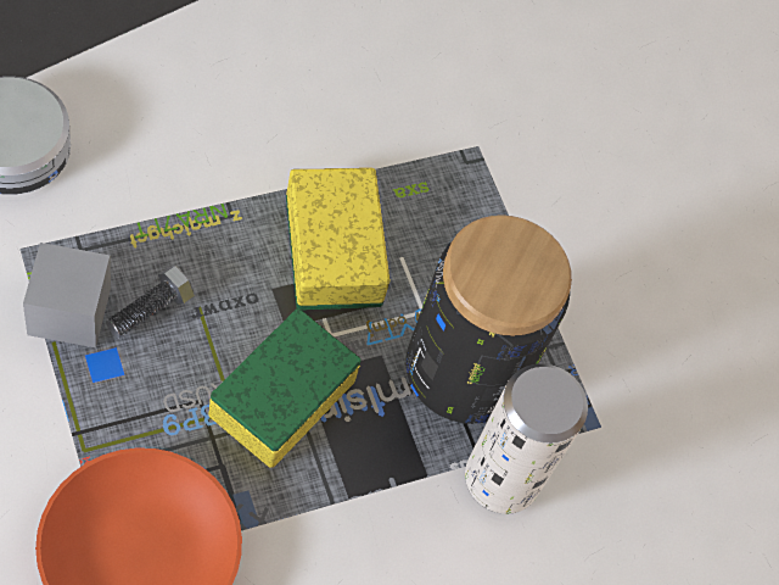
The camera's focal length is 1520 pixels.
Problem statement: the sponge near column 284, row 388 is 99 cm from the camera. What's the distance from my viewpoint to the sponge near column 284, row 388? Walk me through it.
Distance ≈ 99.0 cm (your figure)
So the depth is 99.0 cm.
